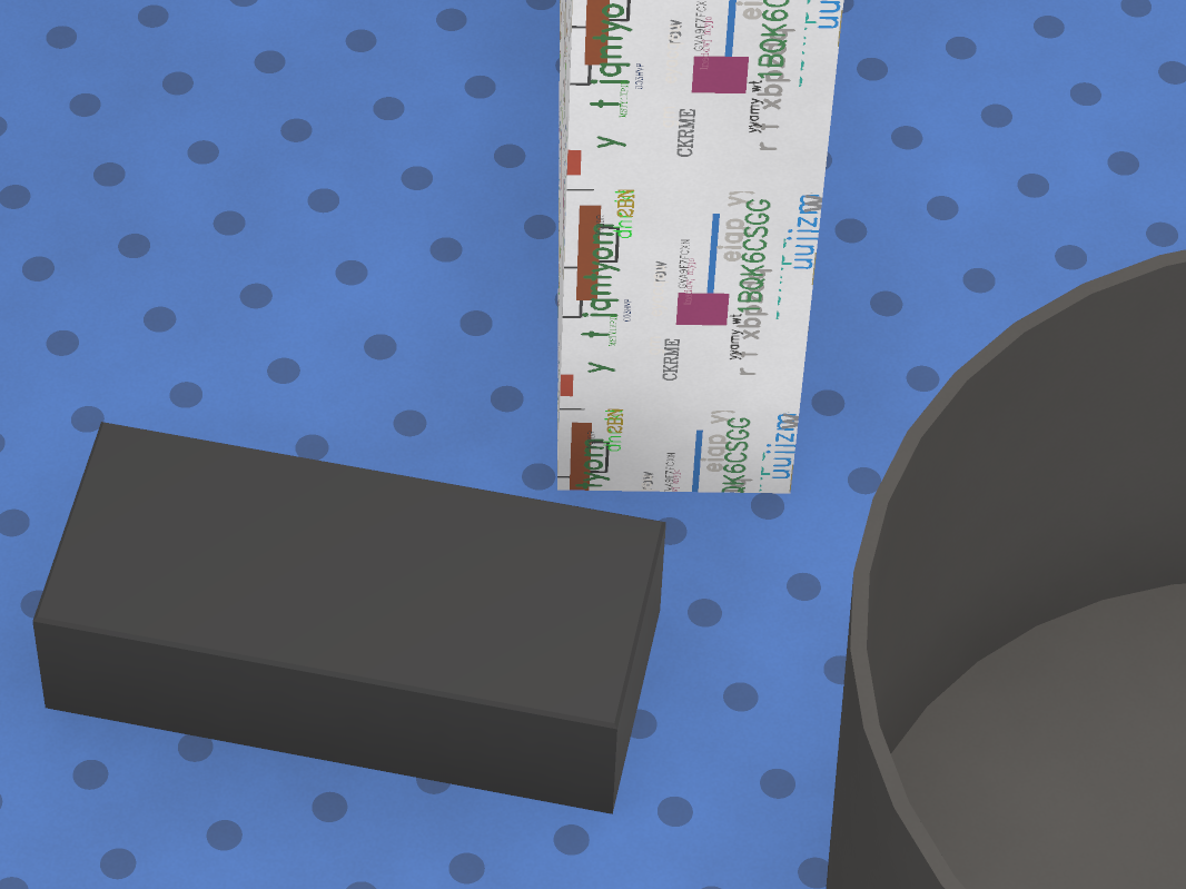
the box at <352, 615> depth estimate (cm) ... 85.4
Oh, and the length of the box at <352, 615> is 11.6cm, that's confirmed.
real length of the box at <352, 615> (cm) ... 11.6
